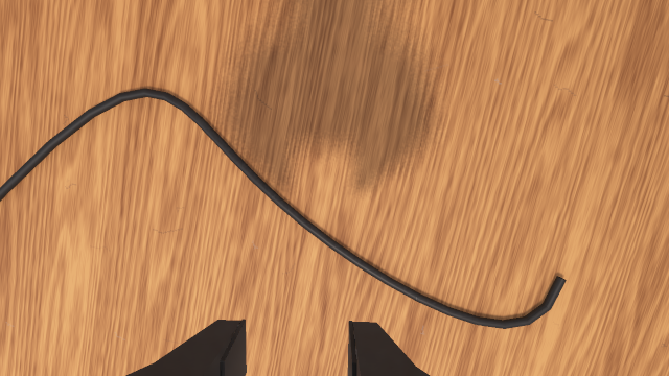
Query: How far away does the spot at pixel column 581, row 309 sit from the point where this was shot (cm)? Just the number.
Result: 18.9
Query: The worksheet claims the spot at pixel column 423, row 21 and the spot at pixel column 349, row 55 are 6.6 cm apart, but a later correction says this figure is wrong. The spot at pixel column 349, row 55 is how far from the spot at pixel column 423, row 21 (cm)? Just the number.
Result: 4
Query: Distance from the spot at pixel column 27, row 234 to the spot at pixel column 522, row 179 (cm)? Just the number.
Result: 27.4
